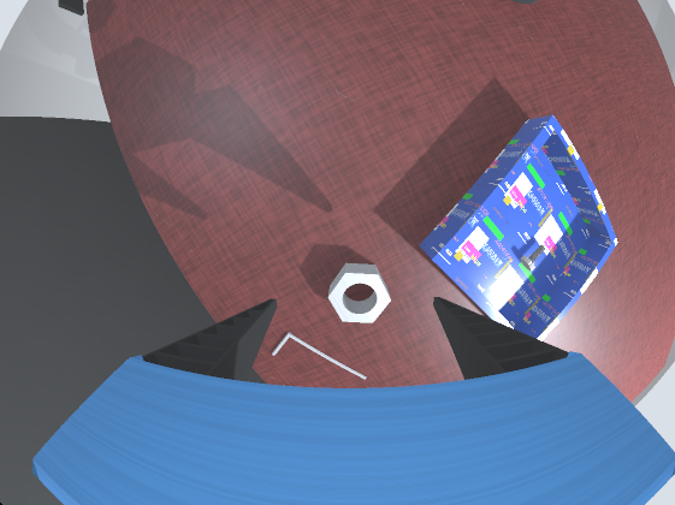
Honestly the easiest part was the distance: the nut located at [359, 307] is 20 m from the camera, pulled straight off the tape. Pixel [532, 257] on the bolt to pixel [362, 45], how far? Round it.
21 centimeters

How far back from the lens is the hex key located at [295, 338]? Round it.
22 centimeters

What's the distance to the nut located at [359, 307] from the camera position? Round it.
Roughly 20 centimeters. The 20 m figure must have the wrong number or unit.

